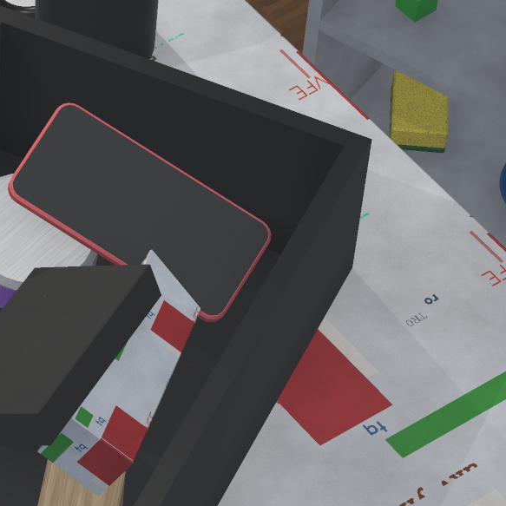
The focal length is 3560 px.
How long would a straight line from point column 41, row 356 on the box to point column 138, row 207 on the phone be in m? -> 0.16m
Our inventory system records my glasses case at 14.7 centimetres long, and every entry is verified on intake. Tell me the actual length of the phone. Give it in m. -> 0.15m
